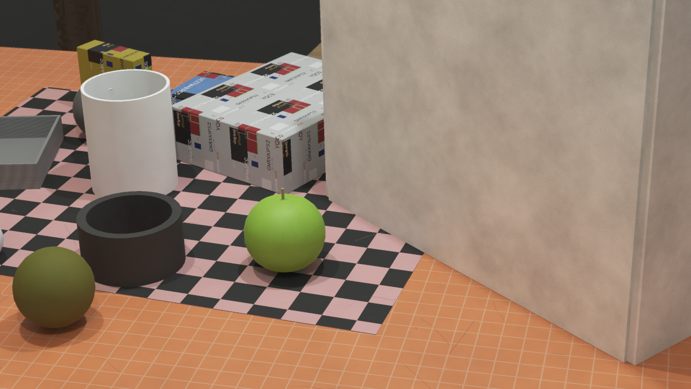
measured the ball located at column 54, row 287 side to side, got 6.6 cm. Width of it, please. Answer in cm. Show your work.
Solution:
Physical span = 6.6 cm (your figure)
Answer: 6.6 cm
